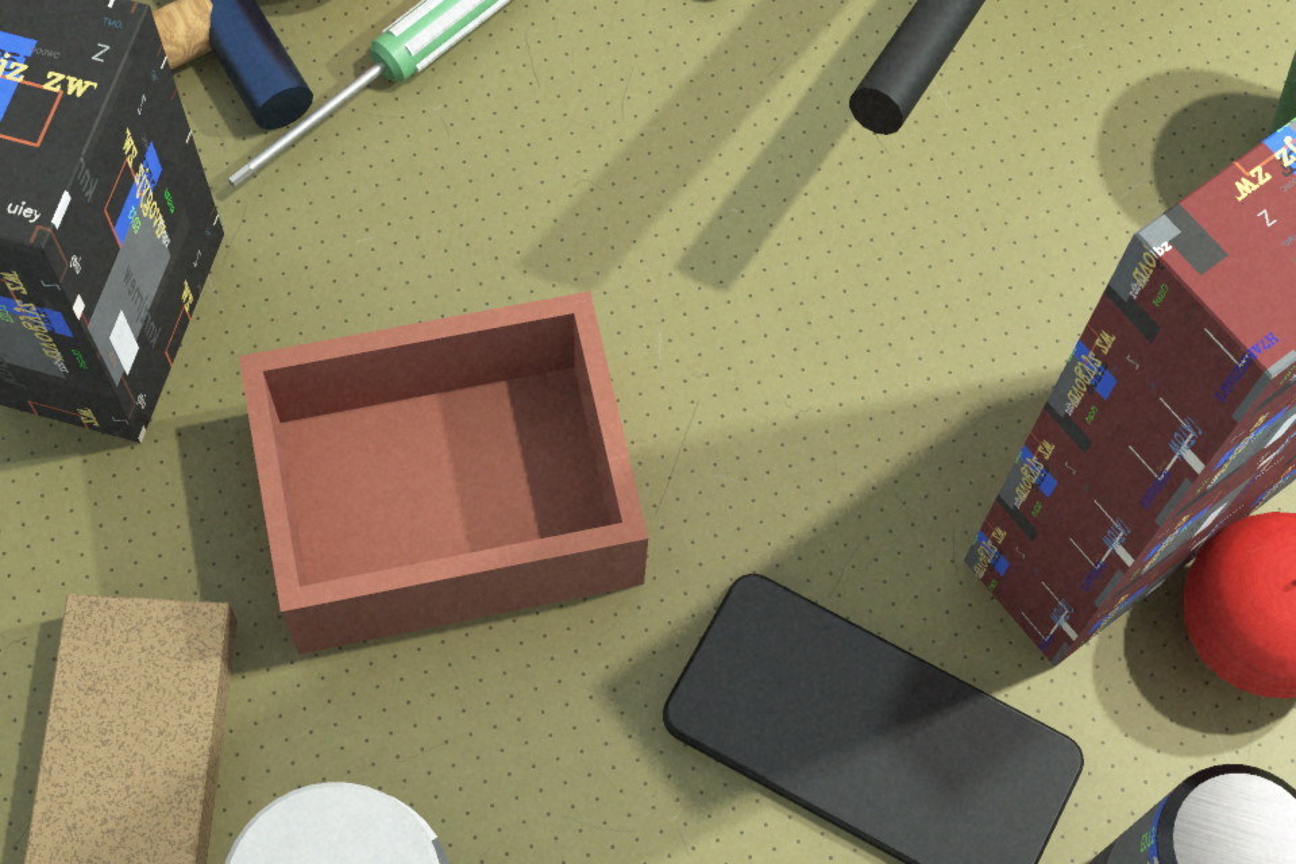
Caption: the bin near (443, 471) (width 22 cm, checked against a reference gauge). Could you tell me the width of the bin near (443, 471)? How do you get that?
Physical size ≈ 22.0 cm (your figure)
So the width is 22.0 cm.
